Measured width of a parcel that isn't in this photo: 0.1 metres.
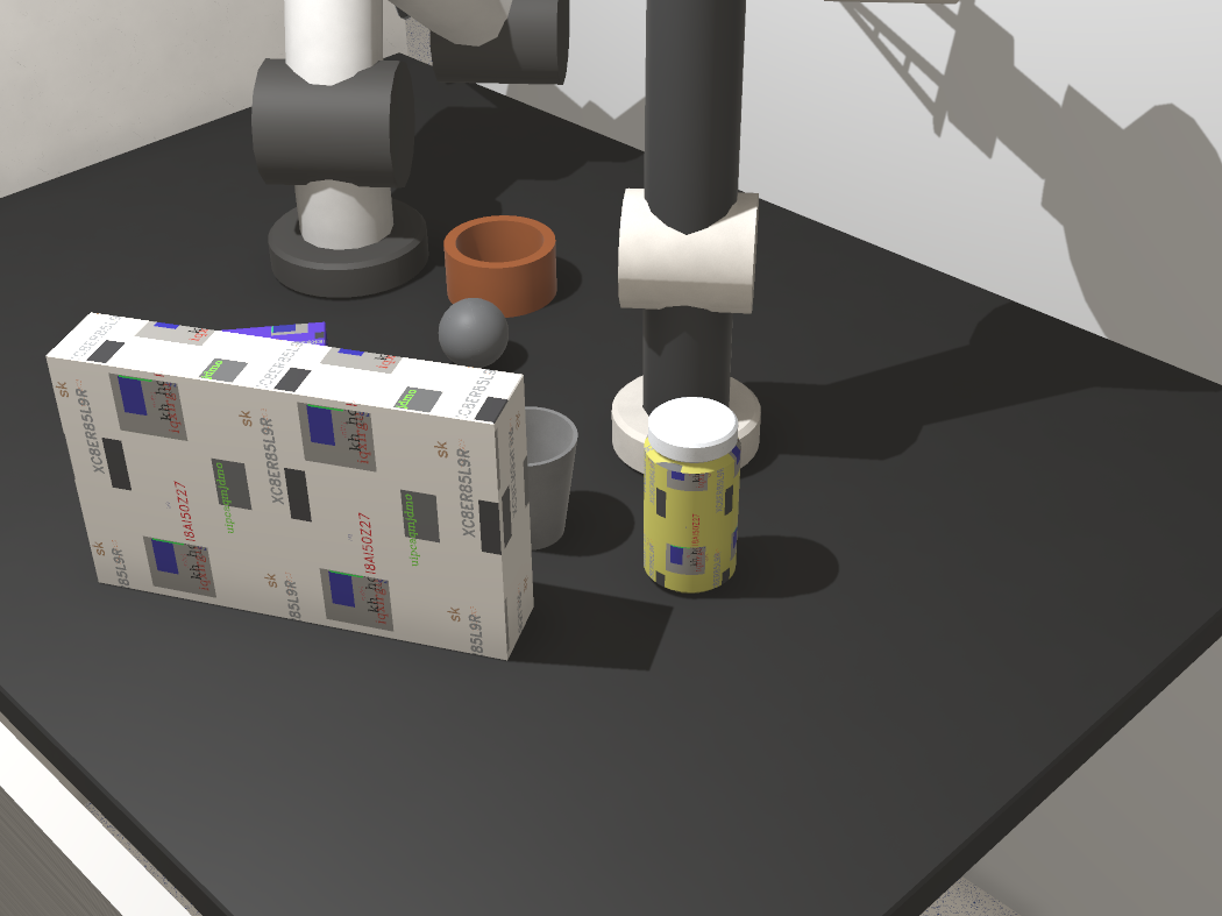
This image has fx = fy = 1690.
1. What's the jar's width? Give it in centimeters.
6.1 cm
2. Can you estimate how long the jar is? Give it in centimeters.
13.1 cm
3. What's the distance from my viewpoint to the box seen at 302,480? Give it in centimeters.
105 cm
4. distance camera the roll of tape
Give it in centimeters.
141.8 cm
